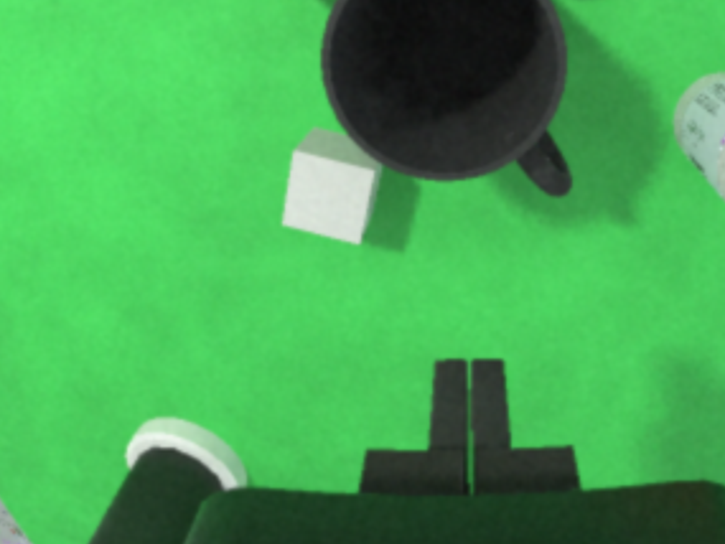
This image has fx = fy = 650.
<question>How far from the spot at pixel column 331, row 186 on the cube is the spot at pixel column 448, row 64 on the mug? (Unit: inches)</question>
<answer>Roughly 3.2 inches in a straight line.</answer>
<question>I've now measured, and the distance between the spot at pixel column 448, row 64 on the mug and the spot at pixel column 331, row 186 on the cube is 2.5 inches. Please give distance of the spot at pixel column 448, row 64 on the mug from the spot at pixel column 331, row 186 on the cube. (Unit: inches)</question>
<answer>It's 2.5 inches.</answer>
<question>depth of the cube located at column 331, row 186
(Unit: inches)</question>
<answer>That's 9.3 inches.</answer>
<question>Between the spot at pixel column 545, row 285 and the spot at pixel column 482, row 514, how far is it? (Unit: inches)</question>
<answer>Straight line: 8.5 inches.</answer>
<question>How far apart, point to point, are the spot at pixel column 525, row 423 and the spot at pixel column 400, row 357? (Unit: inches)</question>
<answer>It comes to 2.9 inches.</answer>
